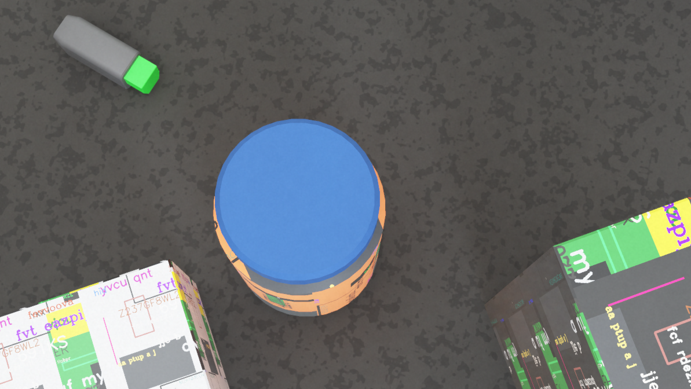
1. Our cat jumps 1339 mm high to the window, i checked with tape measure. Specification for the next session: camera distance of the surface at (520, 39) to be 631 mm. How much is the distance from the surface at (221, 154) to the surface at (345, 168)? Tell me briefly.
Looks like 131 mm.
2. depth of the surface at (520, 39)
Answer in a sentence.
That's 522 mm.
